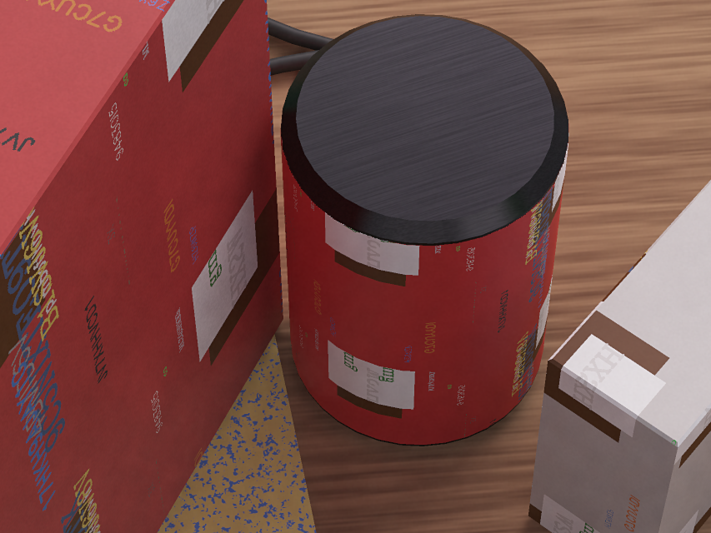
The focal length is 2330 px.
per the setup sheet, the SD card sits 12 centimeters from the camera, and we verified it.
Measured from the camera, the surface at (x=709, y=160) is 72.3 centimeters away.
